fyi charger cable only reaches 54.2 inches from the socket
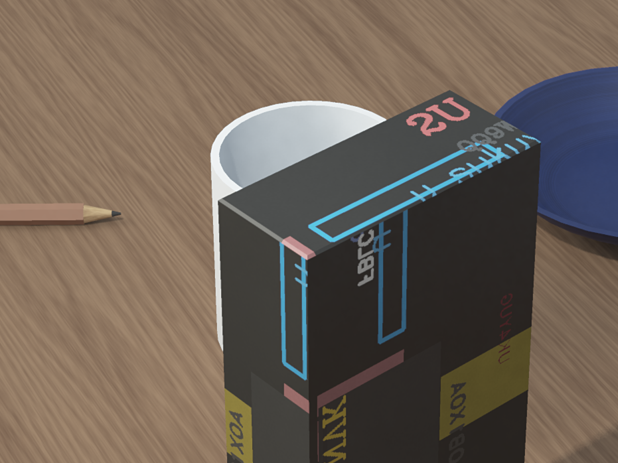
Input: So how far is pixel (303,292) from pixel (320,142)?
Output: 10 inches.
